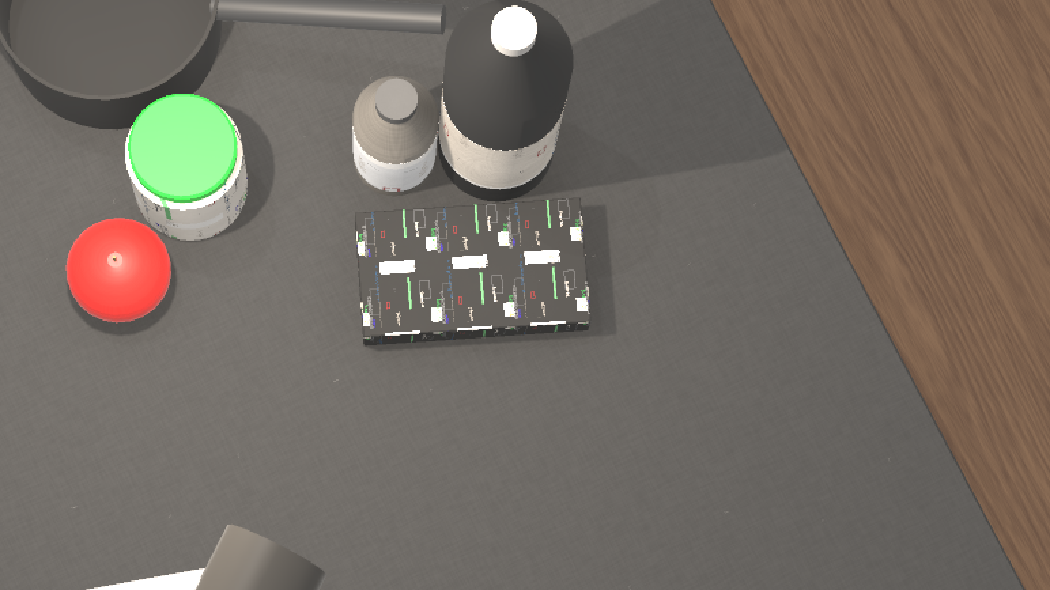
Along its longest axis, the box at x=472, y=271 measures 0.17 m.
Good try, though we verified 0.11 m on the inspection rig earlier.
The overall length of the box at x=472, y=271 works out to 0.11 m.
